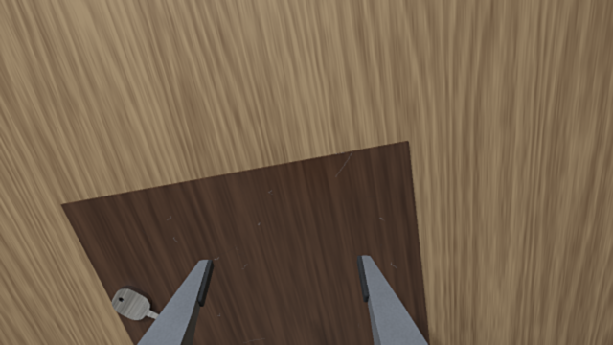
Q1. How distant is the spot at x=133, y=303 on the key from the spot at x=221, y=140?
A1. It's about 140 millimeters.

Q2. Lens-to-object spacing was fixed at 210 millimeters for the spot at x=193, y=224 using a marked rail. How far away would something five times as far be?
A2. Going by the figure you gave, it's 1050 millimeters.

